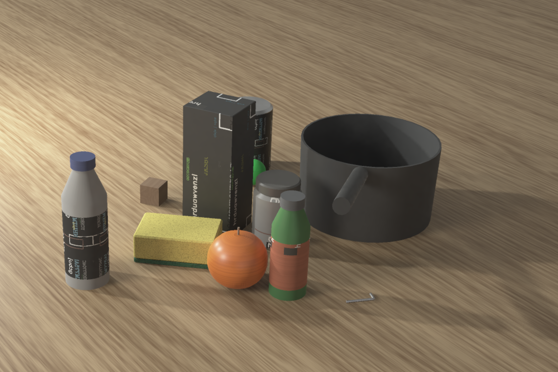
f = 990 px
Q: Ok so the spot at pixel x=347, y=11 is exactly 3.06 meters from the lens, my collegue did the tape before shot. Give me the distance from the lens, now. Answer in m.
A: 3.06 meters from the camera.
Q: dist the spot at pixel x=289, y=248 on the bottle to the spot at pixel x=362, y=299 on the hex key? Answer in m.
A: I get 0.15 meters.
